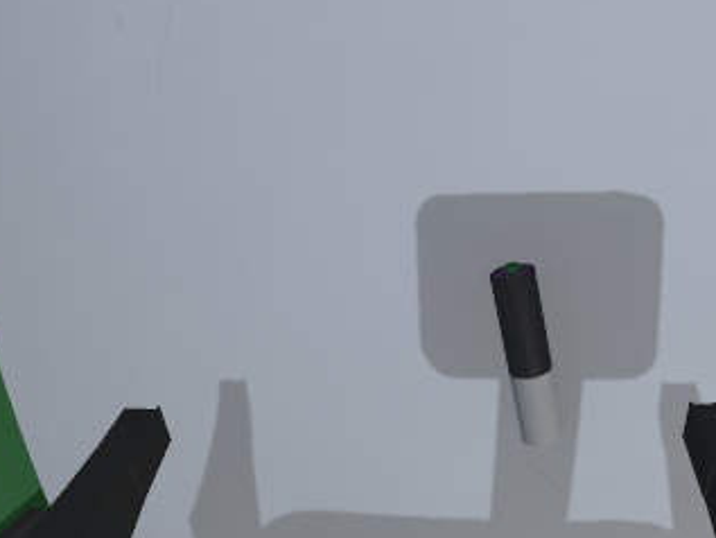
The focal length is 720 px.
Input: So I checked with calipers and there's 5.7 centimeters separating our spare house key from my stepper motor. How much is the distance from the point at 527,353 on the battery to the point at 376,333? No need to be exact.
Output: About 4 centimeters.
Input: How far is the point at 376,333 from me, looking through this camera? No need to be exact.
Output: About 18 centimeters.
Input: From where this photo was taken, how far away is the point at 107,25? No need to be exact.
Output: About 18 centimeters.
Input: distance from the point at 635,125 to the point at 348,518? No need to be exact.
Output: About 14 centimeters.
